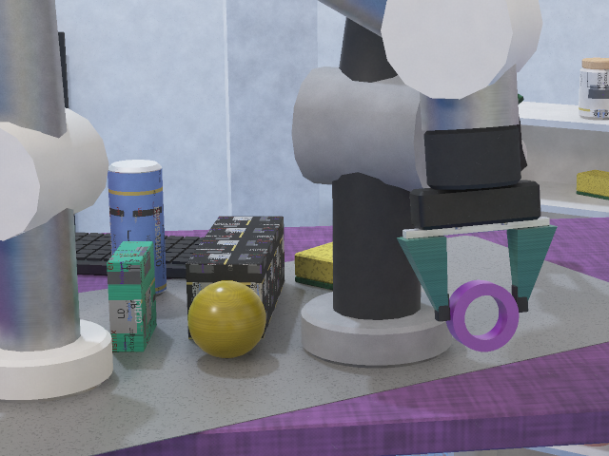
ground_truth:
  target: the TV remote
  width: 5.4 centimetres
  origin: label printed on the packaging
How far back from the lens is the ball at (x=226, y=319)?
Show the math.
True size: about 6.5 cm
Endpoints: (199, 346), (254, 292)
Size in pixels = sqrt((254 - 199)^2 + (346 - 292)^2) = 77 px
Focal length: about 1250 px
Depth = focal length * true size / size in pixels = 1250 * 6.5 / 77 = 105.5 cm
